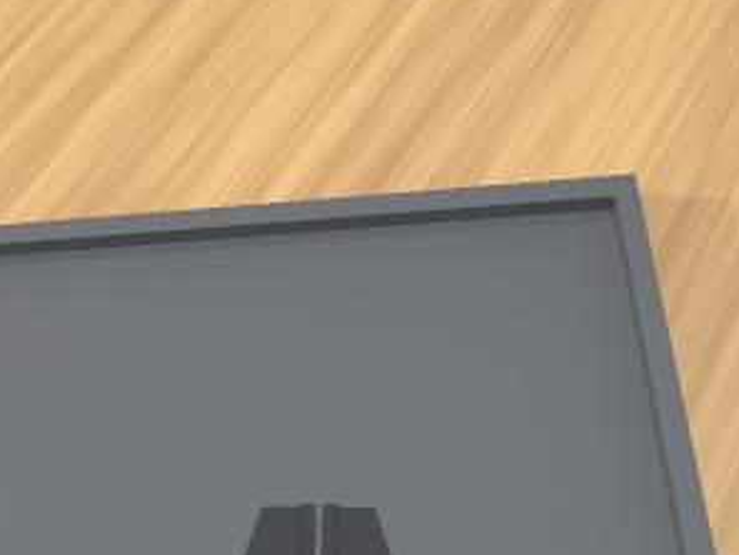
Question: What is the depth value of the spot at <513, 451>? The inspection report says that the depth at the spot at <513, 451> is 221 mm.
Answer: 221 mm

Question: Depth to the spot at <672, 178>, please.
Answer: 248 mm

